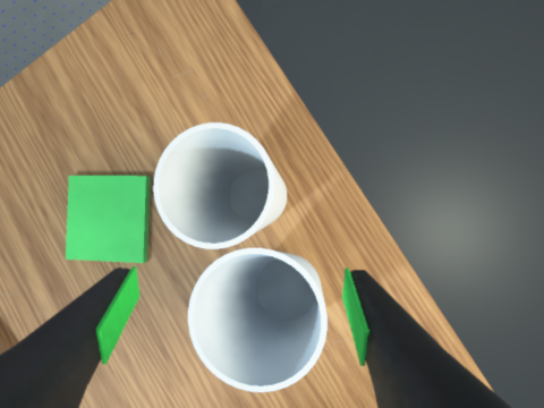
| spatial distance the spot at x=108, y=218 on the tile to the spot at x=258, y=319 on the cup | 6.1 in |
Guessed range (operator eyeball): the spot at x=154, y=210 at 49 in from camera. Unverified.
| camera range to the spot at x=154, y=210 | 14.4 in |
